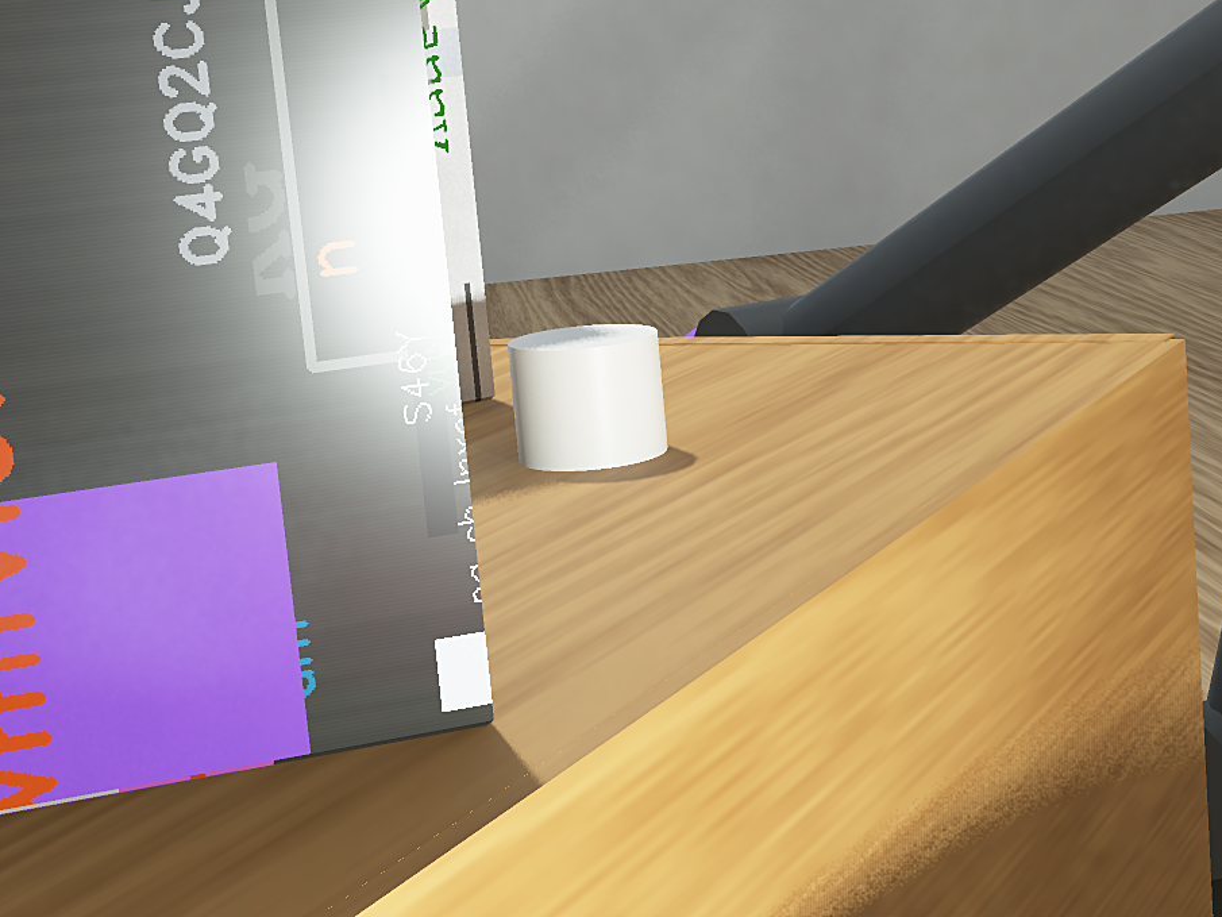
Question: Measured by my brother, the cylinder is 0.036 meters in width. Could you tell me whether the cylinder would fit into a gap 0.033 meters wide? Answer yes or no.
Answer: no

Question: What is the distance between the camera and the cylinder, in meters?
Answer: ~0.571 meters

